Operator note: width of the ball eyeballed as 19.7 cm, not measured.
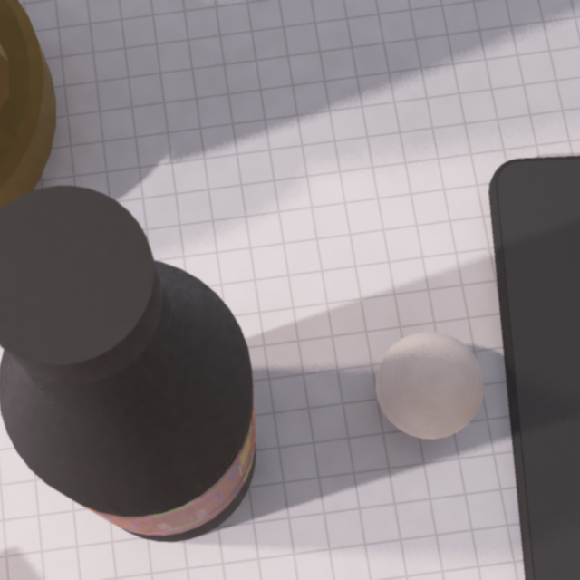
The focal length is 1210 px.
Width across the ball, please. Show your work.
Distance from the camera: about 39.5 cm
Edge pixels: (376, 385), (483, 385)
Apparent size = 483 - 376 = 107 px
True size = distance from the camera * apparent size / focal length = 39.5 * 107 / 1210 = 3.5 cm
